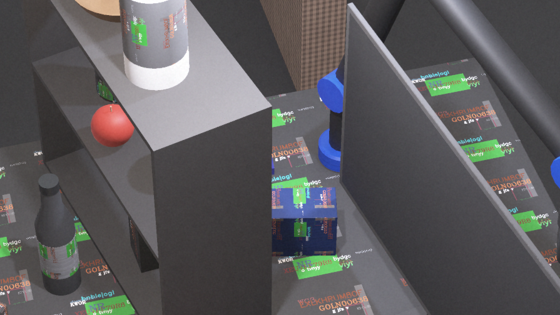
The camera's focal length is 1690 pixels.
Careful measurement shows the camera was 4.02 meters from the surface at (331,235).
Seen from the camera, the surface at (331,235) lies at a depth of 4.02 meters.
